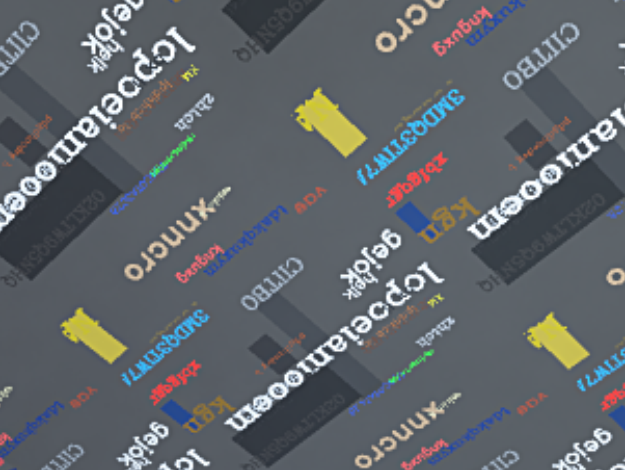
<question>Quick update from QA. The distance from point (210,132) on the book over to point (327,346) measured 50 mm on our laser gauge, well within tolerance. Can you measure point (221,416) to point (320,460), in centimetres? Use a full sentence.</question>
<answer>The direct distance between point (221,416) and point (320,460) works out to 2.3 centimetres.</answer>
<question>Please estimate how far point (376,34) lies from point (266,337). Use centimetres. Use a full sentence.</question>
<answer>In the real scene, point (376,34) and point (266,337) are separated by 6.4 centimetres, point to point.</answer>
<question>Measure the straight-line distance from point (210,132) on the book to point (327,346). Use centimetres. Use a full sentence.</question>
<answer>Going straight from point (210,132) on the book to point (327,346) covers 5 centimetres.</answer>
